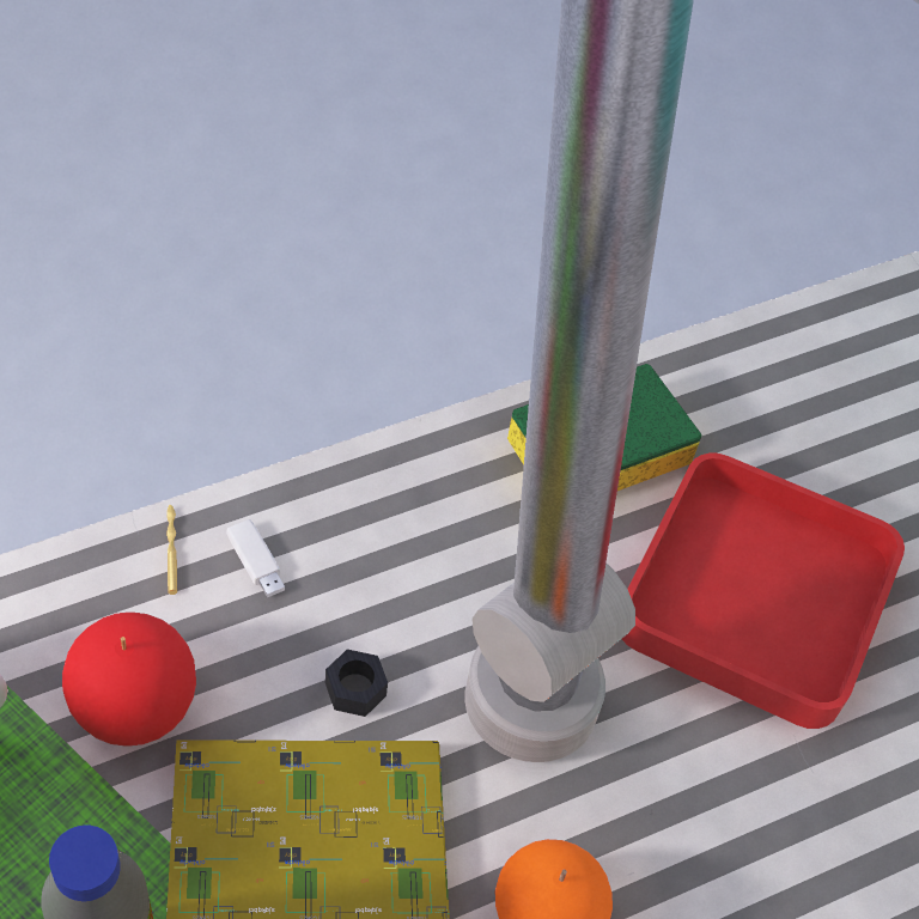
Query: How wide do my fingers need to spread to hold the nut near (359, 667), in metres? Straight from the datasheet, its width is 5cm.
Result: 0.05 metres.
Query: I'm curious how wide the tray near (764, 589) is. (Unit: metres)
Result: 0.193 metres.
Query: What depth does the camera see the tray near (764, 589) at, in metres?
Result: 1.294 metres.
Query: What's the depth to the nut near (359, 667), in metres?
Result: 1.232 metres.
